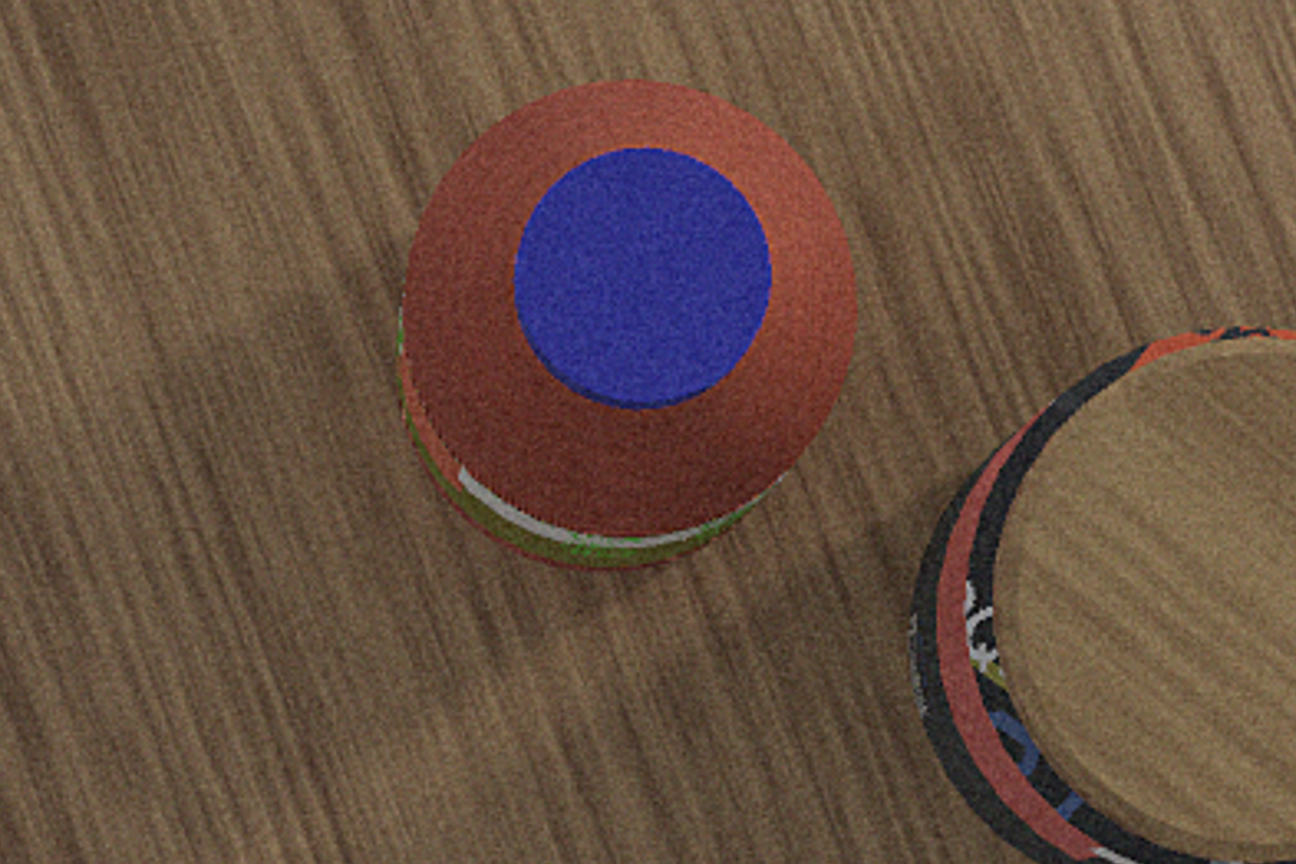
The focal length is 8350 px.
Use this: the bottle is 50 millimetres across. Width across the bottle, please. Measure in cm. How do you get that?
Real size = 5.0 cm (as stated)
So the width is 5.0 cm.
